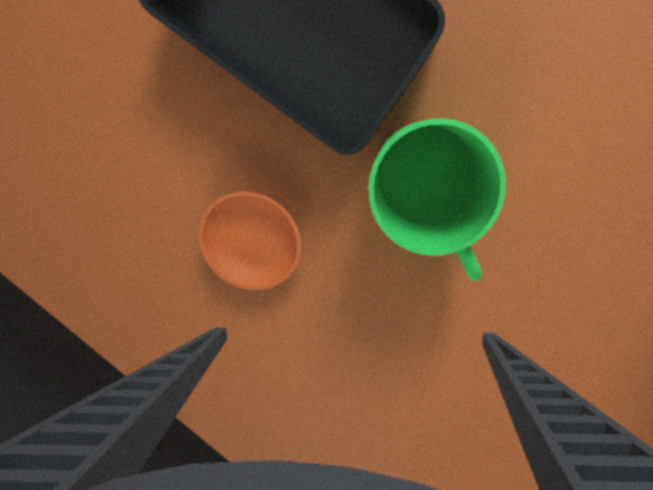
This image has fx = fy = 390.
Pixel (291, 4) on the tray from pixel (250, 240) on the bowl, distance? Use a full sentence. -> The direct distance between pixel (291, 4) on the tray and pixel (250, 240) on the bowl works out to 18cm.
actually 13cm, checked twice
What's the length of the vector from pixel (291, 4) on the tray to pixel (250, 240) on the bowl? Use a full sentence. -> Measured in 3D, the distance from pixel (291, 4) on the tray to pixel (250, 240) on the bowl is 13cm.
